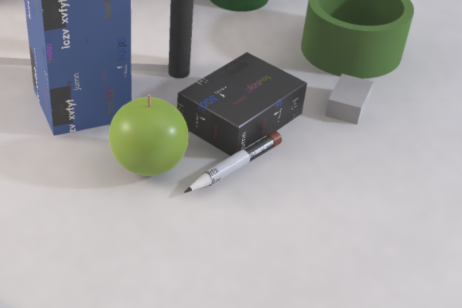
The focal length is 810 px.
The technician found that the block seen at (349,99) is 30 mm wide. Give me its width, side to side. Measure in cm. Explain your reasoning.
Real size = 3.0 cm (as stated)
Answer: 3.0 cm
